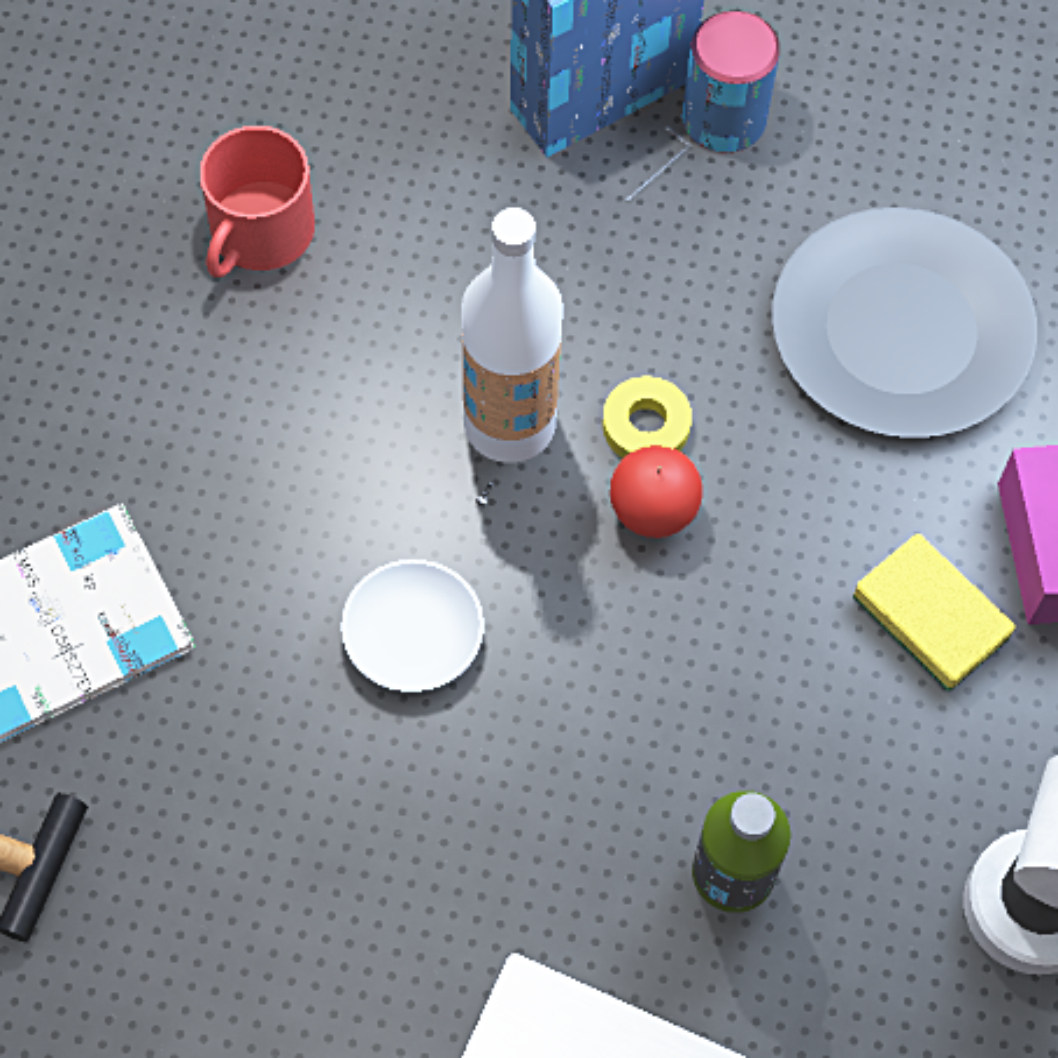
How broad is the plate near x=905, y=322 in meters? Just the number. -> 0.22
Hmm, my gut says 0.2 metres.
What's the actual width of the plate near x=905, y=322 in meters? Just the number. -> 0.22
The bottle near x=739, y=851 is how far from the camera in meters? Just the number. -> 1.66
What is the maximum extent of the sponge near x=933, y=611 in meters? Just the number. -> 0.11
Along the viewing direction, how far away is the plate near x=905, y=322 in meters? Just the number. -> 1.97
